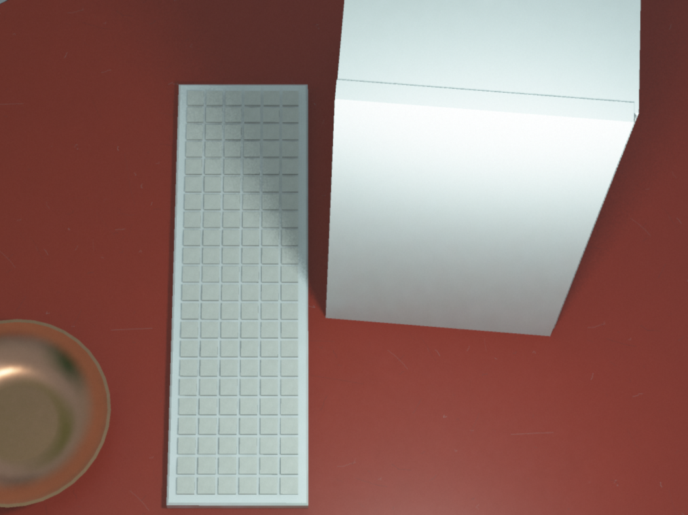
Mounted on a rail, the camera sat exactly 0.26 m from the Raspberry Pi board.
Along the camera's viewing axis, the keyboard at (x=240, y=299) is 1.7 m out.
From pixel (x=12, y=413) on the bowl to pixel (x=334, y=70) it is 0.5 m.
